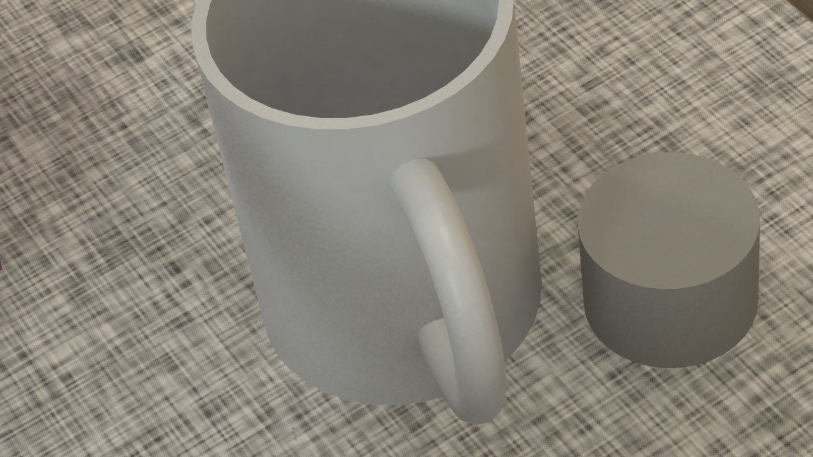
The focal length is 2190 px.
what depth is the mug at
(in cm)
43.2 centimetres

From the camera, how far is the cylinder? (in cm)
47 centimetres

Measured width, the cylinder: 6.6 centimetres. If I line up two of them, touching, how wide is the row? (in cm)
13.2 centimetres

